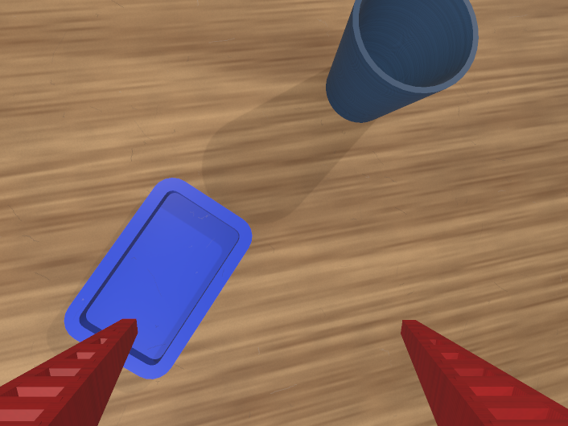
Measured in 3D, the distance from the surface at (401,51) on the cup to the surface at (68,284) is 246 millimetres.
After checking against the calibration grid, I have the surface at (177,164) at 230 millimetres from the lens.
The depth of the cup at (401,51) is 232 millimetres.
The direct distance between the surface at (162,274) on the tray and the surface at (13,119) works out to 123 millimetres.
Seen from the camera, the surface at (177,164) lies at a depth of 230 millimetres.
